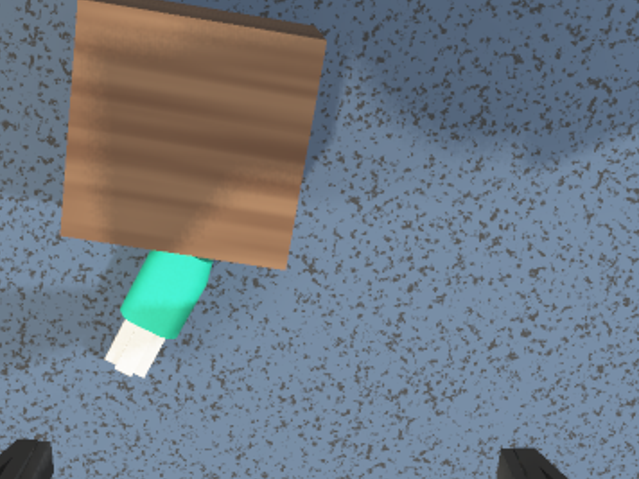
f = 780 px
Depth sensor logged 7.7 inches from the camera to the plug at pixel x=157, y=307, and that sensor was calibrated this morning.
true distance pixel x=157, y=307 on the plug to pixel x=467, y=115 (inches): 3.6
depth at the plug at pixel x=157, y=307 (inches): 7.7
